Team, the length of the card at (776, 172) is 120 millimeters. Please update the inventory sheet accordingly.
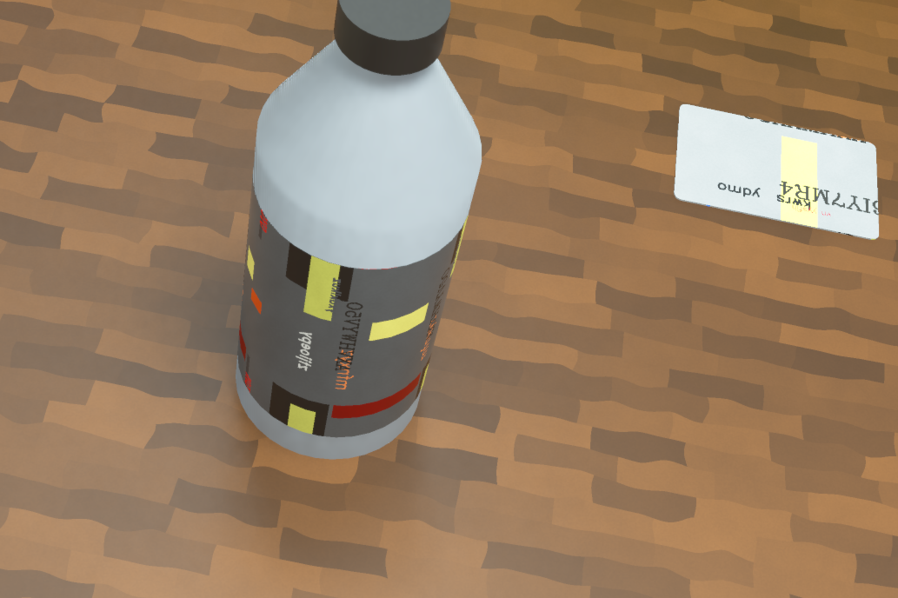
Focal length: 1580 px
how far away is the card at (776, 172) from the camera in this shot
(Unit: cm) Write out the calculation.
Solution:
Actual span ≈ 12.0 cm (given)
Edge pixels: (676, 151), (876, 192)
Apparent span = √((876 − 676)² + (192 − 151)²) = 204 px
Distance from the camera = focal length × actual span / apparent span = 1580 × 12.0 / 204 = 92.9 cm
